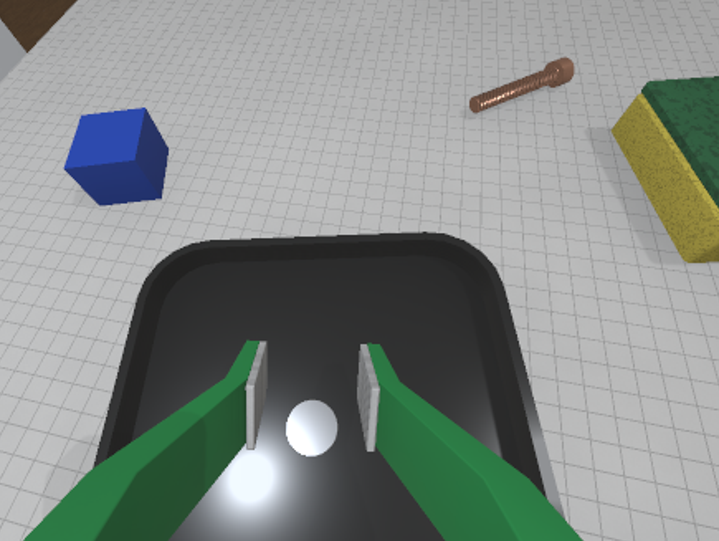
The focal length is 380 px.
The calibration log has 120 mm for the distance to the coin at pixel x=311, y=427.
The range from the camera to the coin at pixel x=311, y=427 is 120 mm.
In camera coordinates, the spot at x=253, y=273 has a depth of 146 mm.
